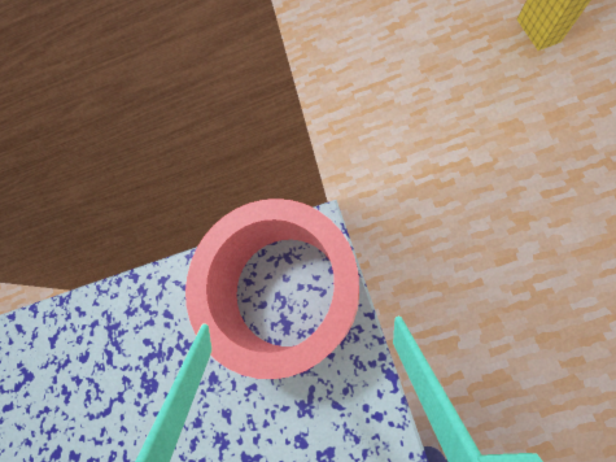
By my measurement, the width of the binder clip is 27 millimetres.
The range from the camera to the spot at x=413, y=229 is 1074 millimetres.
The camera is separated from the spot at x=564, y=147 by 1070 millimetres.
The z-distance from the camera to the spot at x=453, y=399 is 914 millimetres.
